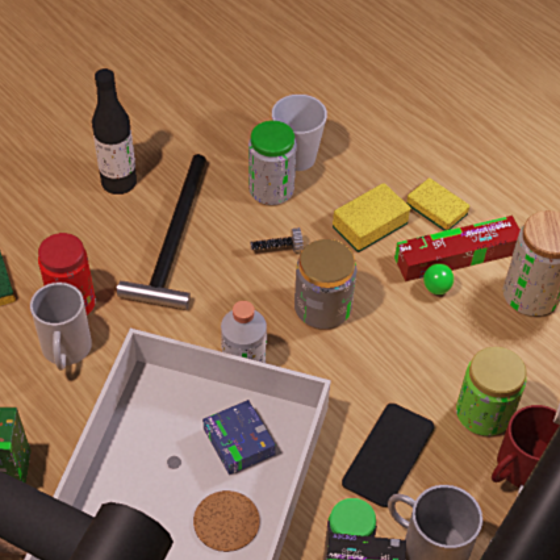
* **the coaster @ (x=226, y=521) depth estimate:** 1.56 m
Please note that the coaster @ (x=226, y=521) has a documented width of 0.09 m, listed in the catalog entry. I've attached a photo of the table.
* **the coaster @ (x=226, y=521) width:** 0.09 m
